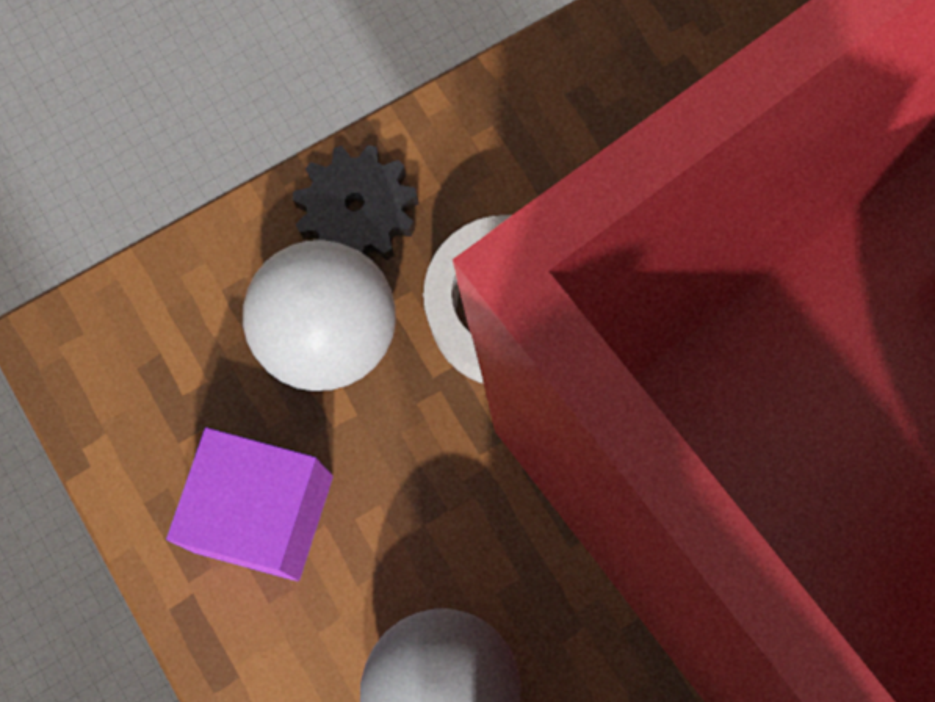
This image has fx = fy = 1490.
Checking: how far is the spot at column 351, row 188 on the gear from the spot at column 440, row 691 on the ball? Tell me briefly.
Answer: approx 6.2 in
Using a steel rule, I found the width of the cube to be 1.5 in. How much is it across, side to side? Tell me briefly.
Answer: 1.5 in, as you mentioned.
